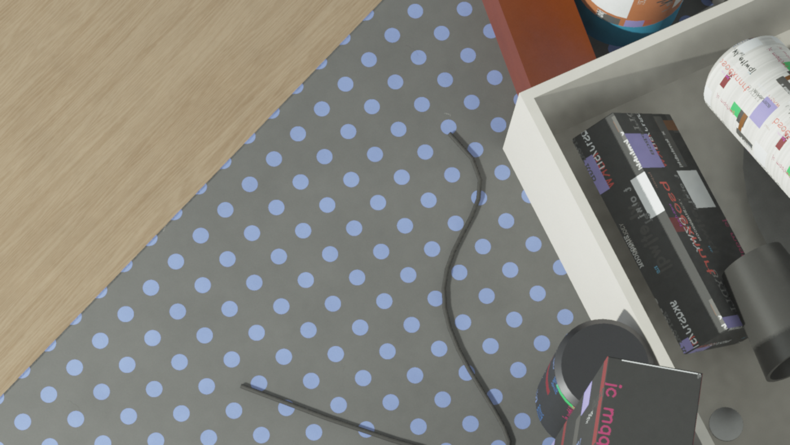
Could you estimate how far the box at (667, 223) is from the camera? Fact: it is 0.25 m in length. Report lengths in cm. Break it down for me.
Real size ~ 25.0 cm, as given
Opposite edges: (614, 112), (735, 343)
Size in pixels = sqrt((735 - 614)**2 + (343 - 112)**2) = 261 px
Focal length ~ 2140 px
Distance from the camera = focal length * real size / size in pixels = 2140 * 25.0 / 261 = 205.0 cm
